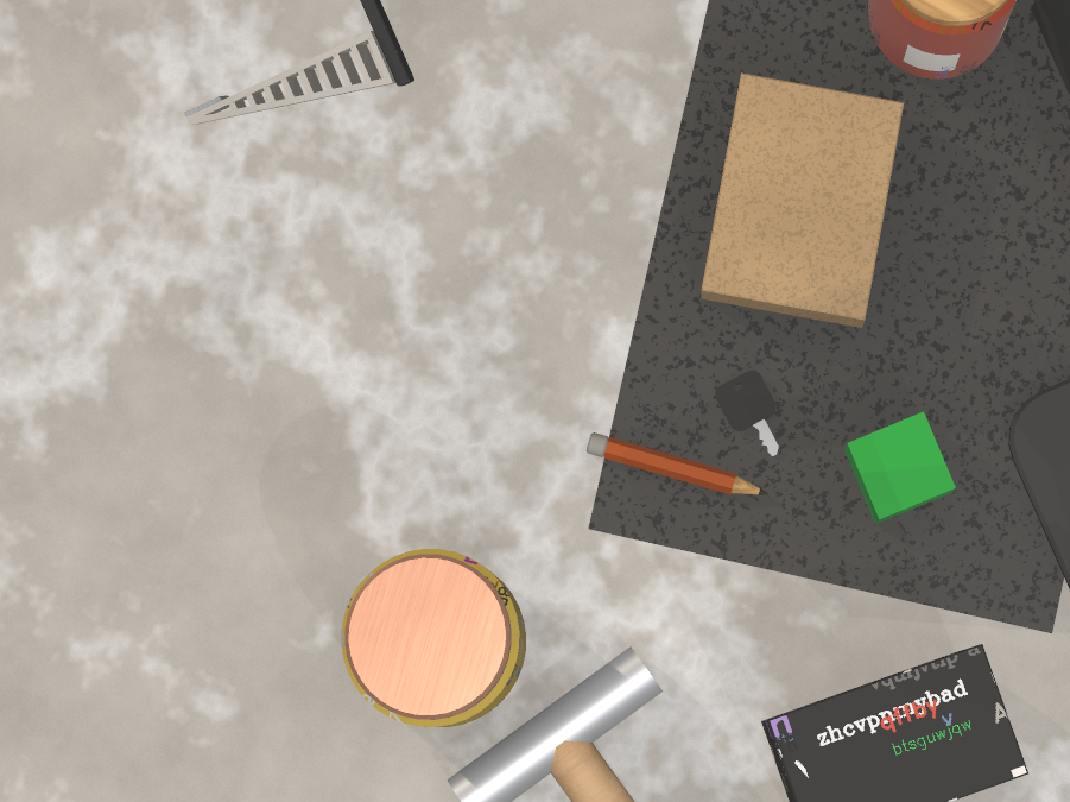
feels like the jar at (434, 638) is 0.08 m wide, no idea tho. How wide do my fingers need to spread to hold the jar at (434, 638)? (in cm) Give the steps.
Depth ≈ 170.1 cm
Opposite edges: (342, 638), (525, 638)
Size in pixels = 525 - 342 = 183 px
Focal length ≈ 3640 px
True size = depth × size in pixels / focal length = 170.1 × 183 / 3640 = 8.6 cm
